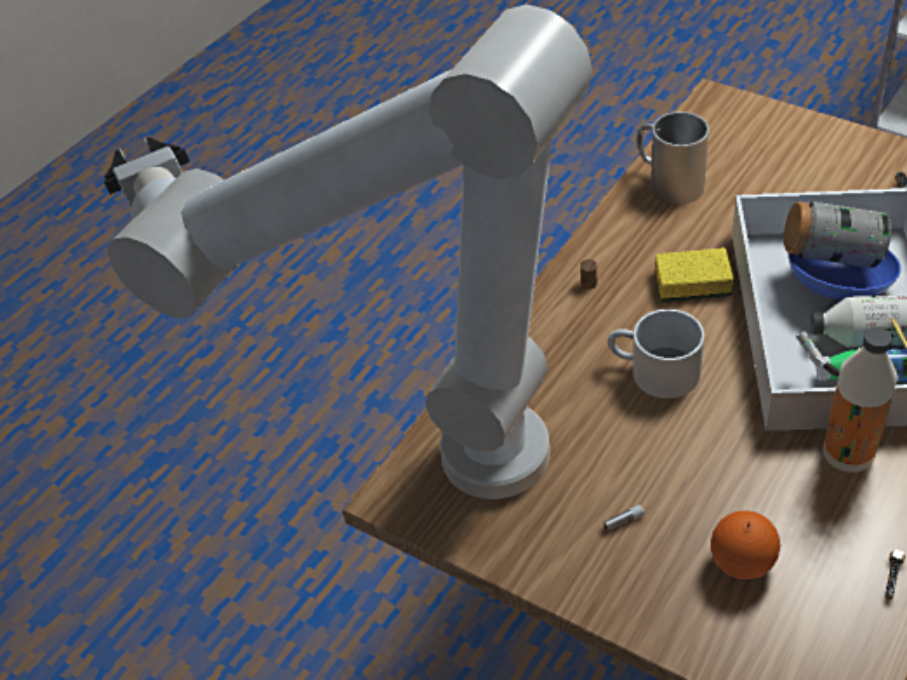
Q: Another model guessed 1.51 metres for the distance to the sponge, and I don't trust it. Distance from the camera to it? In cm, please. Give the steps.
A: Actual size ≈ 10.4 cm
Edge pixels: (657, 278), (730, 271)
Apparent size = √((730 - 657)² + (278 - 271)²) = 73 px
Focal length ≈ 1170 px
Distance from the camera = focal length × actual size / apparent size = 1170 × 10.4 / 73 = 166.7 cm
